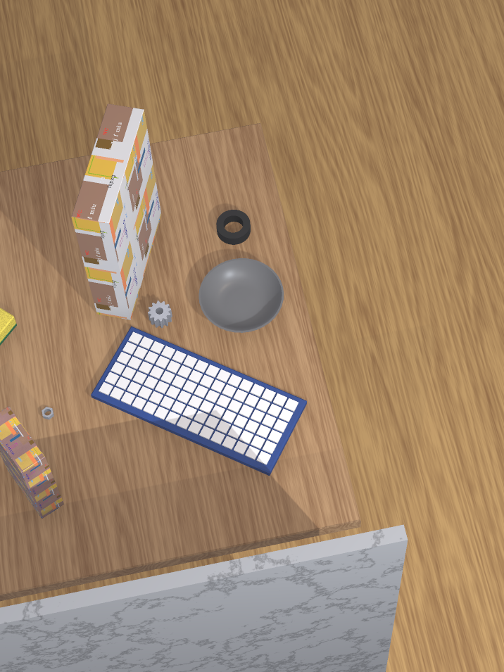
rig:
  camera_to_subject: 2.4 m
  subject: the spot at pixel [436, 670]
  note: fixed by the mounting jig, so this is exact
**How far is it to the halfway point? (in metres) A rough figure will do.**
1.2 m

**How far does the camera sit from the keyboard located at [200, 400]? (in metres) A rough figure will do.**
around 2 m

